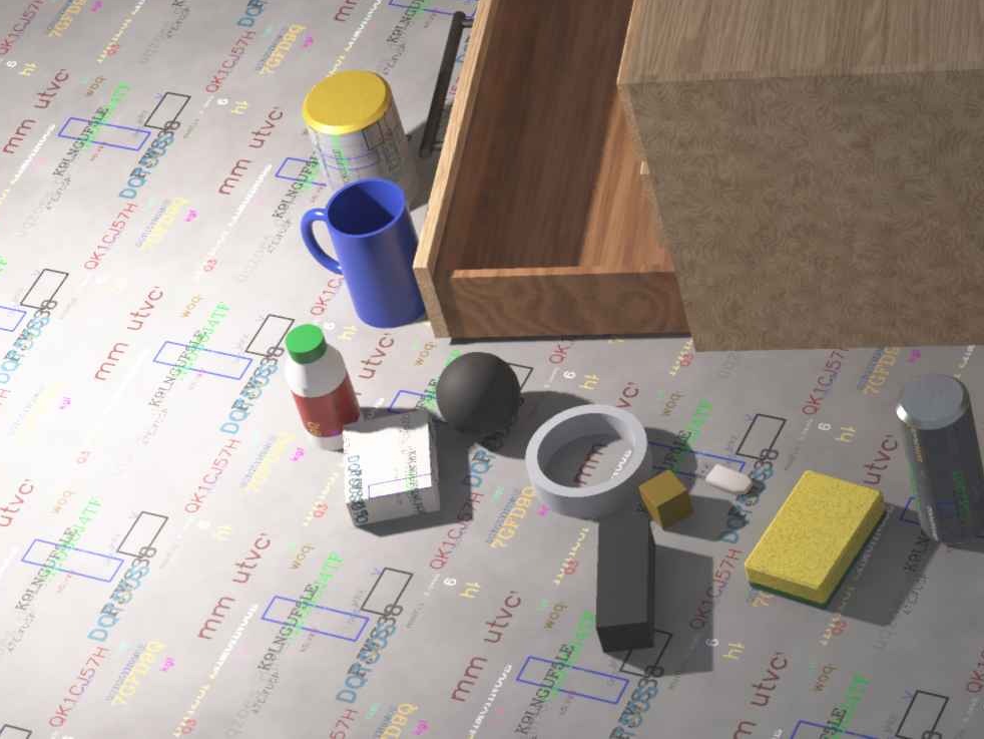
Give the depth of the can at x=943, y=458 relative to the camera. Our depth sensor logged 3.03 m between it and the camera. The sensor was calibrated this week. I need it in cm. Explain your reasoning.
Distance = 303.0 cm (given)
No estimate is needed, so the answer is 303.0 cm.
